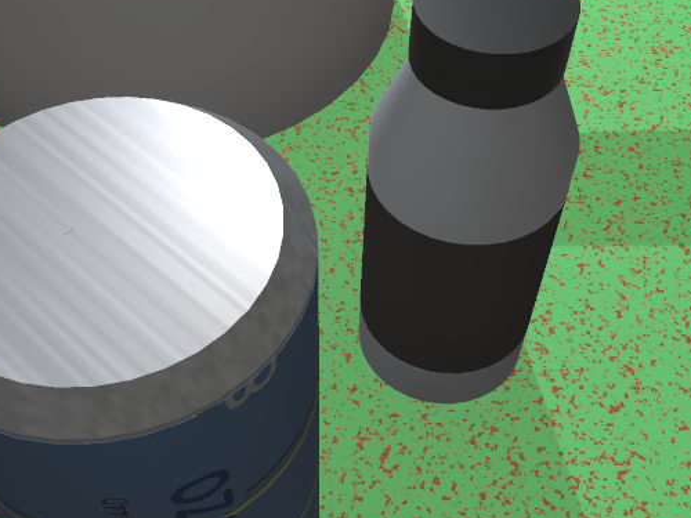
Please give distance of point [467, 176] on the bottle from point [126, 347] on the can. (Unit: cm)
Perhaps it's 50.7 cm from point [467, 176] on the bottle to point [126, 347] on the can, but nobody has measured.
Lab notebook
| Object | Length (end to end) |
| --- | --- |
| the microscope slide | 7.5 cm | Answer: about 10.2 cm
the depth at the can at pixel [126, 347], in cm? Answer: about 10.5 cm
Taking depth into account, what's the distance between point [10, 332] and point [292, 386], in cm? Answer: about 3.5 cm
